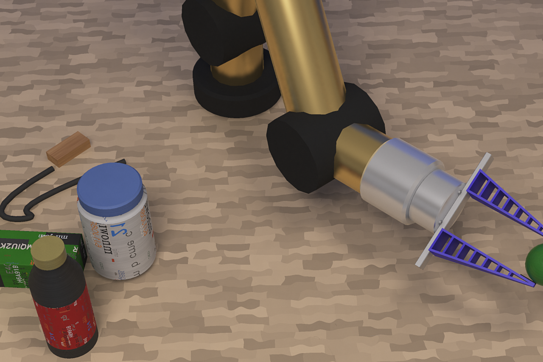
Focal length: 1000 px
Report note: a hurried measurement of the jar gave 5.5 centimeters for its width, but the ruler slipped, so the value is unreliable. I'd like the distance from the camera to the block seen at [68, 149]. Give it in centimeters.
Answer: Roughly 116.1 centimeters from the viewpoint.
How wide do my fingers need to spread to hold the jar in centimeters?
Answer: Close to 6.8 centimeters.
